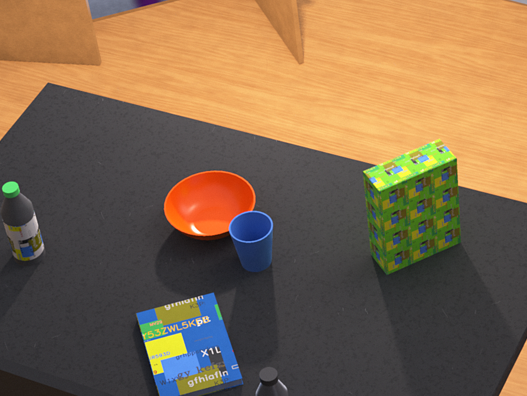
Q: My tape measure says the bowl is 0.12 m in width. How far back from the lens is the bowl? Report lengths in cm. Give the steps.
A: Physical span ≈ 12.0 cm (your figure)
Edge pixels: (181, 232), (235, 174)
Span in the image = √((235 − 181)² + (232 − 174)²) = 79 px
Focal length ≈ 1770 px
Depth = focal length × physical span / span in the image = 1770 × 12.0 / 79 = 268.9 cm
